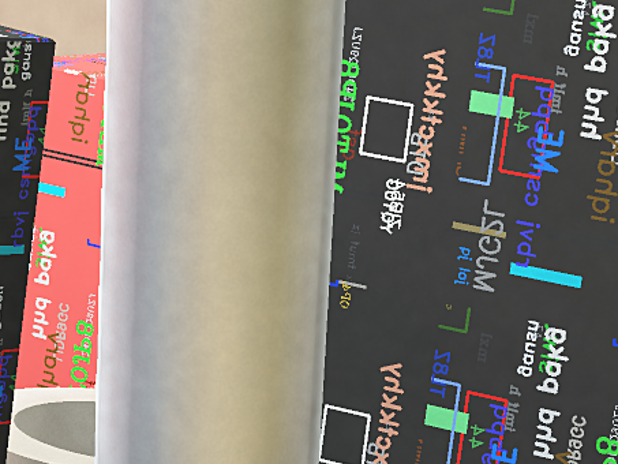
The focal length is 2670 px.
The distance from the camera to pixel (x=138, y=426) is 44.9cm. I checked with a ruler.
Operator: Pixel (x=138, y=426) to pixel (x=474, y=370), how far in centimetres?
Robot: 17.5cm
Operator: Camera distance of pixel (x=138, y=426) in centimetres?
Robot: 44.9cm
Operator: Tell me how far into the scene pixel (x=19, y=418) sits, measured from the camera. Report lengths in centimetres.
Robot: 81.9cm
